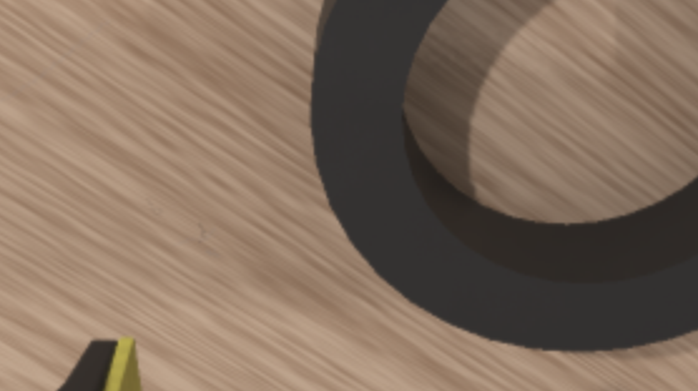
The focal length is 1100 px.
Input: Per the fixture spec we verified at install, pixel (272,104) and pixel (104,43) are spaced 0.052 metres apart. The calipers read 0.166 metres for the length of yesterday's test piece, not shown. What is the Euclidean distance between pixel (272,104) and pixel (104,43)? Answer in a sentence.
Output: The stated value is 0.052 metres.
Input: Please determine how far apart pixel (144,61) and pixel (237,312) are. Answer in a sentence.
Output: I get 0.092 metres.
